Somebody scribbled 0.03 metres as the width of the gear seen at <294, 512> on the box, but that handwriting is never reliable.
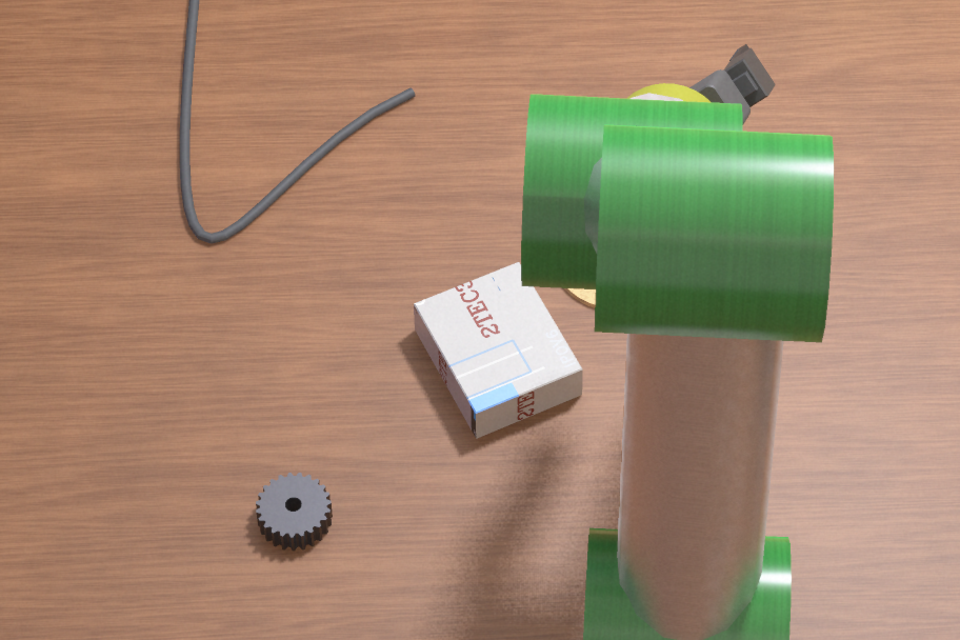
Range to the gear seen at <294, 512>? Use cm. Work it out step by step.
Actual size: about 4.4 cm
Edges: (256, 516), (331, 507)
Apparent size = sqrt((331 - 256)^2 + (516 - 507)^2) = 76 px
Focal length: about 3150 px
Depth = focal length * actual size / apparent size = 3150 * 4.4 / 76 = 182.4 cm
